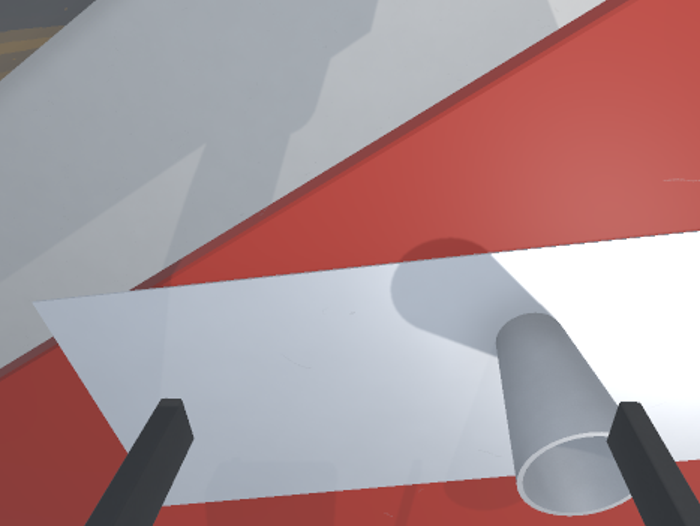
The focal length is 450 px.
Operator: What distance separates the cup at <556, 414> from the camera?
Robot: Approx. 0.221 metres
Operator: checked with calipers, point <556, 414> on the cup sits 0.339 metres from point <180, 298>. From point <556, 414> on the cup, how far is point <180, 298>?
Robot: 0.339 metres
